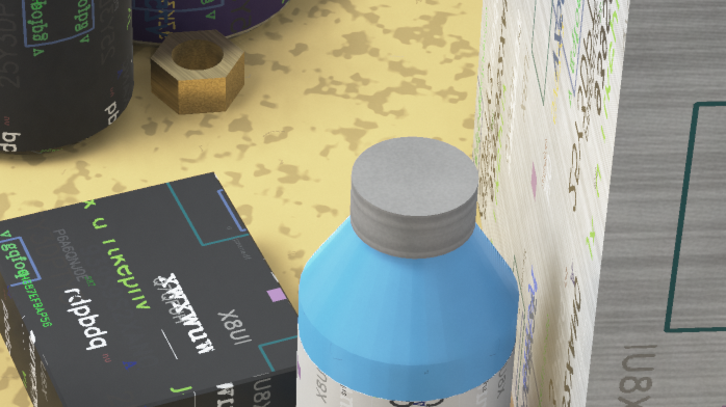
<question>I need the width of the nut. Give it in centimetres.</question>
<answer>around 2.9 cm</answer>
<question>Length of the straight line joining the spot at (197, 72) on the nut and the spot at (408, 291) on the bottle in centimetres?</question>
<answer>around 22.2 cm</answer>
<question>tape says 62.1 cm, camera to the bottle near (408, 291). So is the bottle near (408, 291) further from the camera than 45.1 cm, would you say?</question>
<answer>yep</answer>
